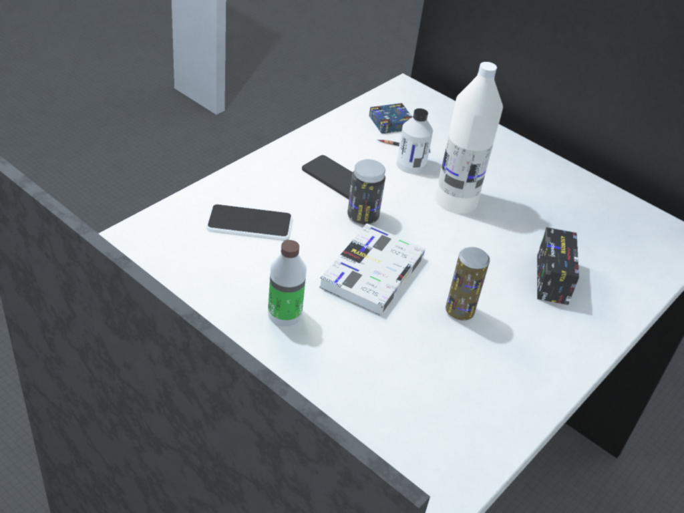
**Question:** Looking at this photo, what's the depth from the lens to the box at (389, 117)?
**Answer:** The depth of the box at (389, 117) is 1938 mm.

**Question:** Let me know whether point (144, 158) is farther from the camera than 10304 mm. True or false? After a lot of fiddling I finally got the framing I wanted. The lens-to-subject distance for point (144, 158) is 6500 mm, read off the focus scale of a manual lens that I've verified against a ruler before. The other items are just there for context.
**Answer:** false

